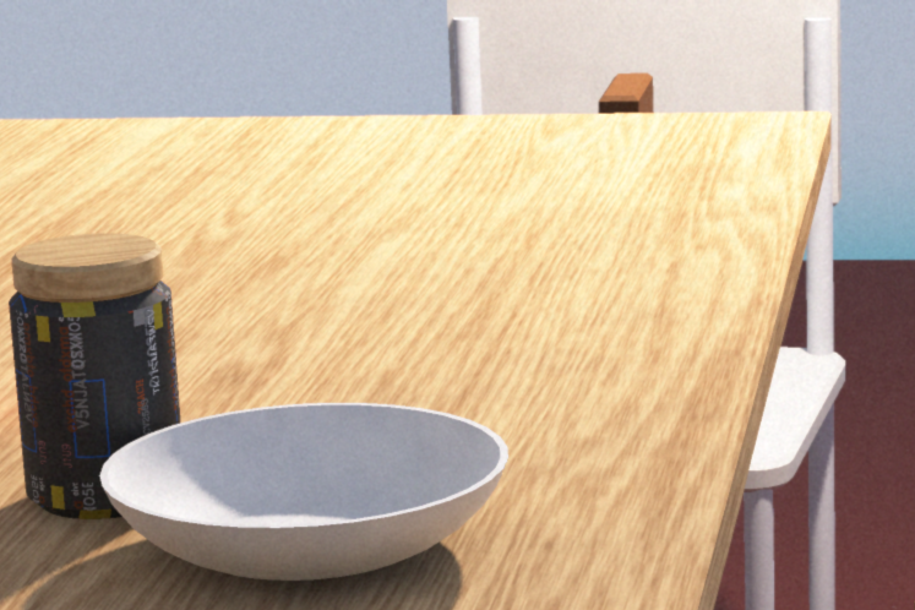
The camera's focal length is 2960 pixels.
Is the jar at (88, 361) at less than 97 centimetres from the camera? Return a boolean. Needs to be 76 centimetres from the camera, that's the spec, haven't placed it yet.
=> false
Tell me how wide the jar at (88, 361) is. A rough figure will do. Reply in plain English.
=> Approximately 7 centimetres.
